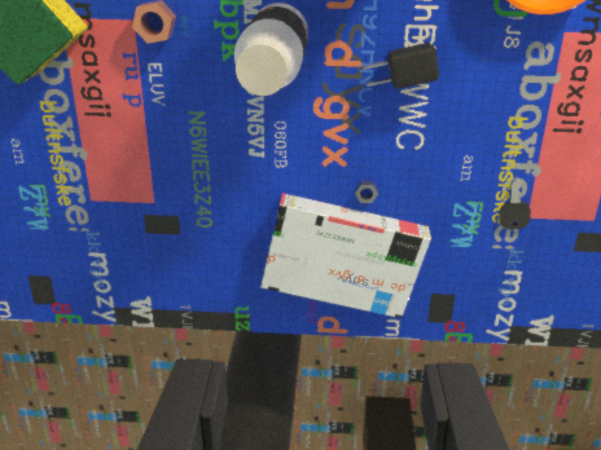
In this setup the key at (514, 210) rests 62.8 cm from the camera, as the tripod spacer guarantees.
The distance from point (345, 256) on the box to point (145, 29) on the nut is 29 cm.
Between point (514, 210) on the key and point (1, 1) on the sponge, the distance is 50.8 cm.
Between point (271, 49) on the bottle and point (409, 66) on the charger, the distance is 15.5 cm.
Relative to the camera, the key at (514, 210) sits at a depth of 62.8 cm.
